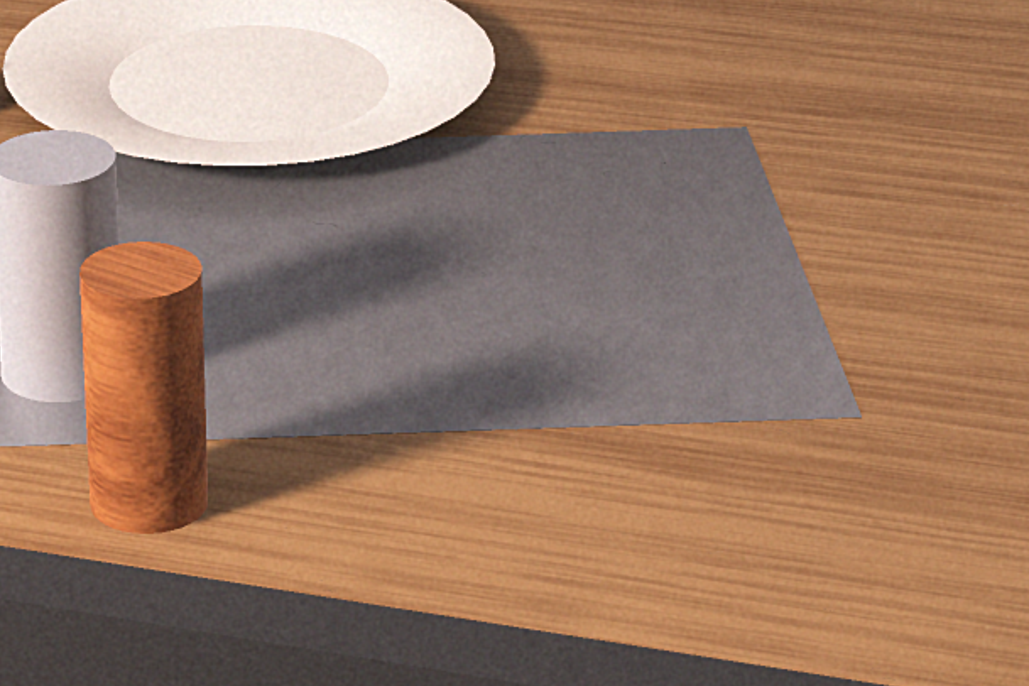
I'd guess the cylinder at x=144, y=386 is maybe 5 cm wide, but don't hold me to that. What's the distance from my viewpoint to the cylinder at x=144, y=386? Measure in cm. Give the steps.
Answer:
Real size ≈ 3.9 cm
Edges: (84, 389), (203, 386)
Size in the image = √((203 - 84)² + (389 - 386)²) = 119 px
Focal length ≈ 3470 px
Distance = focal length × real size / size in the image = 3470 × 3.9 / 119 = 113.7 cm
